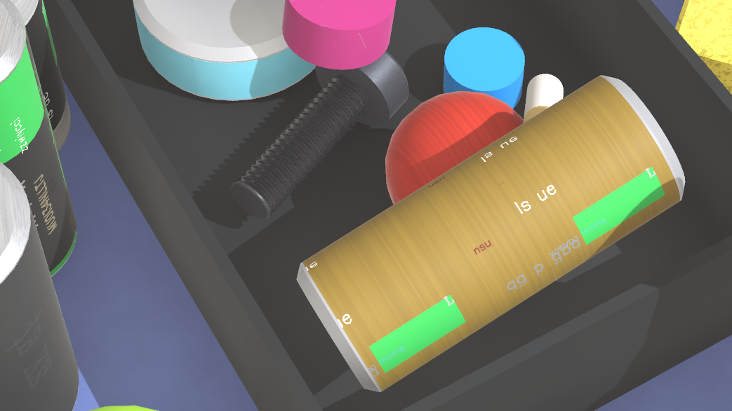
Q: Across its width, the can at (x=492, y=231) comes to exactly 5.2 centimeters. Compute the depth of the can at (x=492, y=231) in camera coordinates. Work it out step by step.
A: Physical size = 5.2 cm (as stated)
Opposite edges: (454, 166), (534, 293)
Apparent size = √((534 − 454)² + (293 − 166)²) = 150 px
Focal length ≈ 1810 px
Depth = focal length × physical size ÷ apparent size = 1810 × 5.2 ÷ 150 = 62.7 cm
